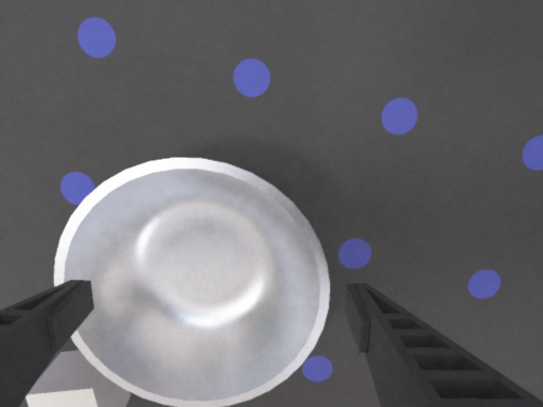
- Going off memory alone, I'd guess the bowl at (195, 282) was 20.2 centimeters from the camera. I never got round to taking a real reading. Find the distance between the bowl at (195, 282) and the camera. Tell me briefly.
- Somewhere near 14.7 centimeters.
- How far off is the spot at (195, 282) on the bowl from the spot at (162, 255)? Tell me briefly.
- Approximately 1.6 centimeters.
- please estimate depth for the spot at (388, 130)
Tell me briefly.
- The camera is 13.7 centimeters from the spot at (388, 130).
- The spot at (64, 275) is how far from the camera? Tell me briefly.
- About 12 centimeters.
